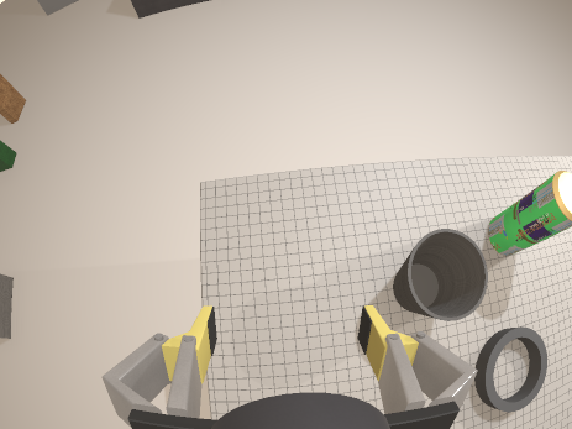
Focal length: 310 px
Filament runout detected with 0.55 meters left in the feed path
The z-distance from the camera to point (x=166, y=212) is 1.06 meters.
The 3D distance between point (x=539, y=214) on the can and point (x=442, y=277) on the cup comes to 0.12 meters.
